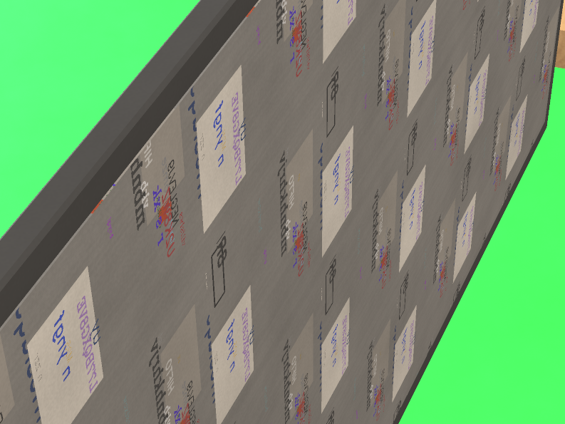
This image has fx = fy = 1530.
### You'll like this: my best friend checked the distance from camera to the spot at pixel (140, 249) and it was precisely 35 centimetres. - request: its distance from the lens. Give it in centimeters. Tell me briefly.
In camera coordinates, the spot at pixel (140, 249) has a depth of 35 centimetres.

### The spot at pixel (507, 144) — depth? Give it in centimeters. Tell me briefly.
Along the camera's viewing axis, the spot at pixel (507, 144) is 72.7 centimetres out.

